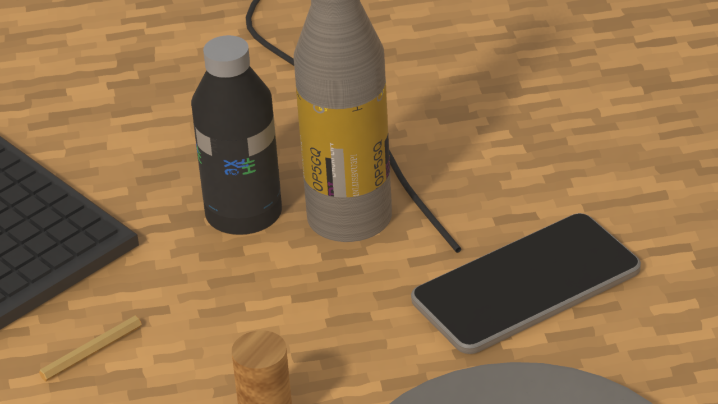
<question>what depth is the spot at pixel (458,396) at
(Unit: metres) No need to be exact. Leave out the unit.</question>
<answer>1.3</answer>
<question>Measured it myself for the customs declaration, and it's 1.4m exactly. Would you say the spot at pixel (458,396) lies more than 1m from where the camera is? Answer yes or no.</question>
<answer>yes</answer>
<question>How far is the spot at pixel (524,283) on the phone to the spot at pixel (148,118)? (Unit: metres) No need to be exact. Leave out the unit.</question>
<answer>0.4</answer>
